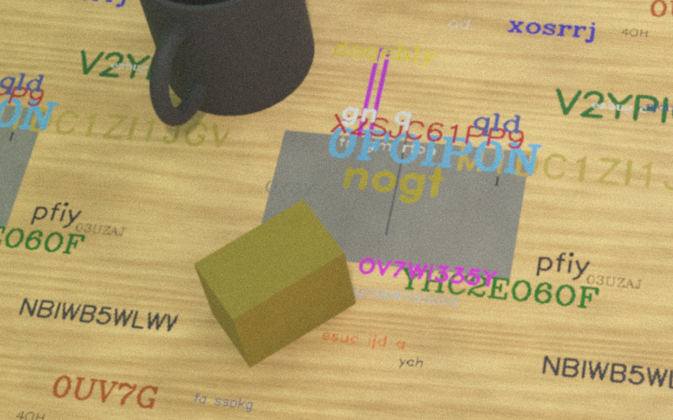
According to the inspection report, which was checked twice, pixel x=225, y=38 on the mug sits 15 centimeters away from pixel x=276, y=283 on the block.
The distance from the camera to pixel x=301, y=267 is 86 centimeters.
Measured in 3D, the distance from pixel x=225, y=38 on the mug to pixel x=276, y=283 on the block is 15 centimeters.
